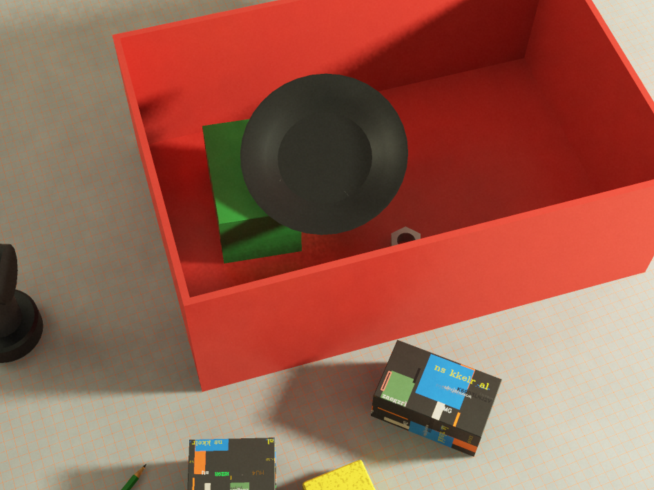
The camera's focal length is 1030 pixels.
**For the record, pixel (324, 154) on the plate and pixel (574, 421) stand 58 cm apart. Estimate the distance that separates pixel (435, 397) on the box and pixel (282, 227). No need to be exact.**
The segment joining pixel (435, 397) on the box and pixel (282, 227) has a length of 38 cm.

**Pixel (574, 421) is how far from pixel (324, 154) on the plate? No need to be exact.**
From pixel (324, 154) on the plate to pixel (574, 421) it is 58 cm.

